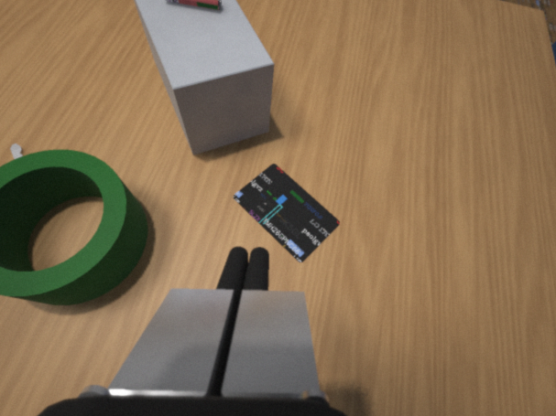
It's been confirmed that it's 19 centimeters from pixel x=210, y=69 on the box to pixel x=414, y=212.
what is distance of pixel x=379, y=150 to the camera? Pixel x=379, y=150 is at a depth of 27.1 centimeters.
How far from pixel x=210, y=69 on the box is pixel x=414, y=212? Measured in 3D, the distance from pixel x=210, y=69 on the box to pixel x=414, y=212 is 19 centimeters.
